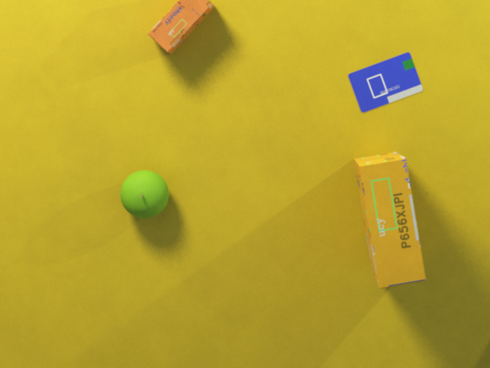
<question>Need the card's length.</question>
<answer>About 0.09 metres.</answer>
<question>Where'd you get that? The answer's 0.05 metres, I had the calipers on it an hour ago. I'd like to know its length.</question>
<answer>0.05 metres.</answer>
